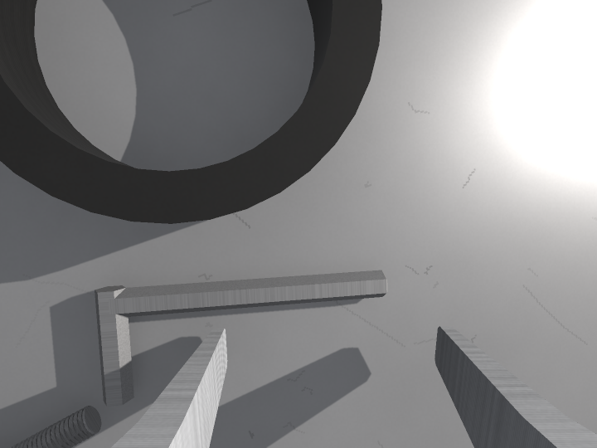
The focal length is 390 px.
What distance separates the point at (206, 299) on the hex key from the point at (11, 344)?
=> 0.056 m
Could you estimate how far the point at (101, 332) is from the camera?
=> 0.104 m
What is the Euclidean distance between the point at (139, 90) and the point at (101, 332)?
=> 0.067 m
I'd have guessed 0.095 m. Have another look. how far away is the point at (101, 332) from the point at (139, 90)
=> 0.067 m
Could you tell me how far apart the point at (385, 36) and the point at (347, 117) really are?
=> 0.042 m
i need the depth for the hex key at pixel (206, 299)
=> 0.107 m
